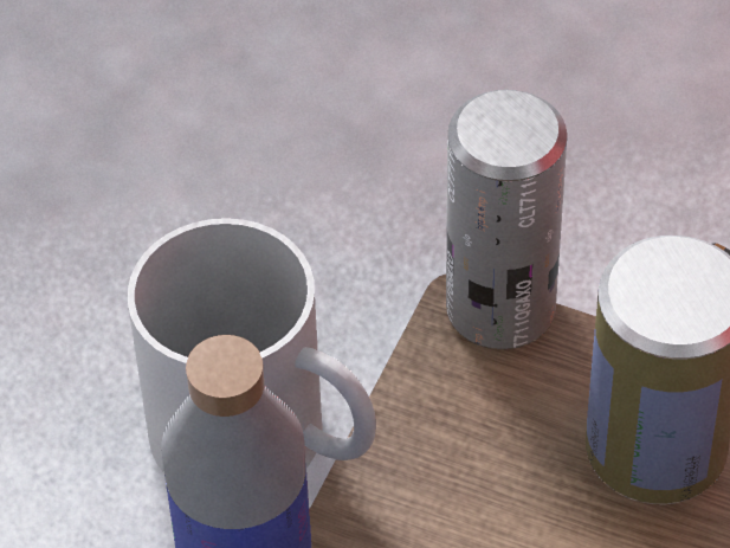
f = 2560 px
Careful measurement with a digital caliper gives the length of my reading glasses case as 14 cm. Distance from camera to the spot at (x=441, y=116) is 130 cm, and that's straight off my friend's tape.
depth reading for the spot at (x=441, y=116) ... 130 cm
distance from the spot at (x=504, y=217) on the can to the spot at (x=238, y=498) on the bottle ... 19.6 cm
